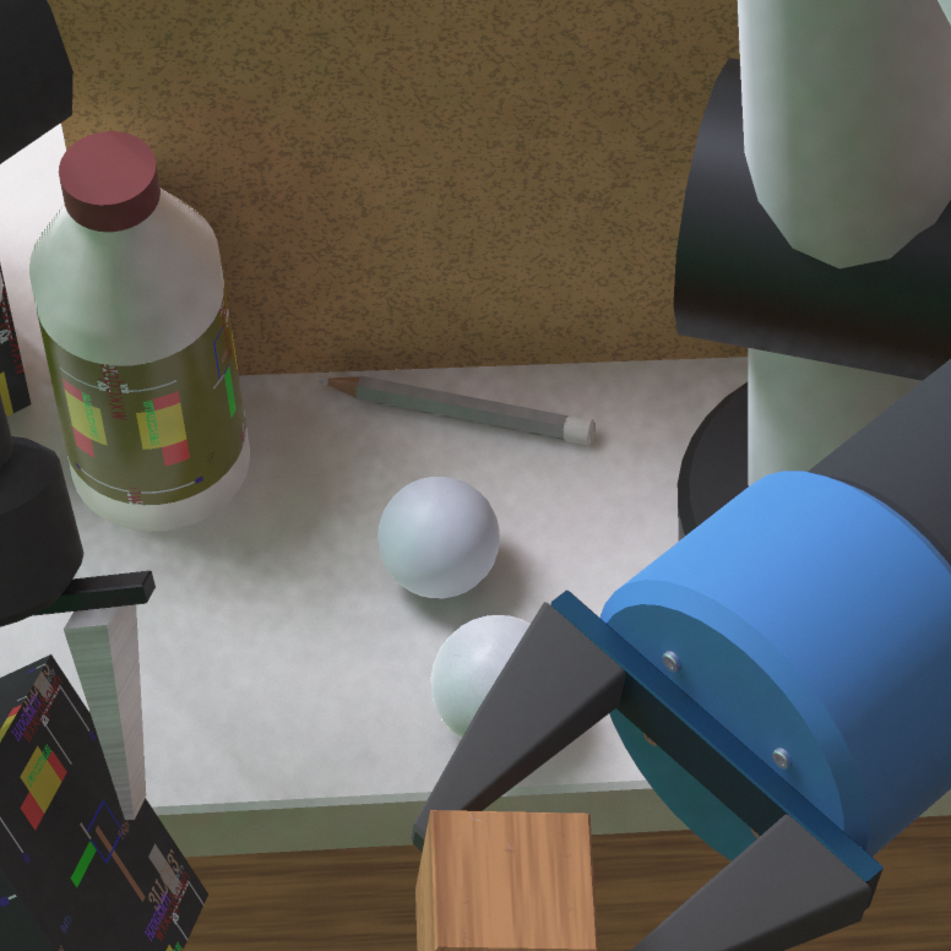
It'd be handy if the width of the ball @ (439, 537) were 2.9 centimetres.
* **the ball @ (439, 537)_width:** 3.9 centimetres.
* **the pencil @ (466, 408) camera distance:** 146.3 centimetres.
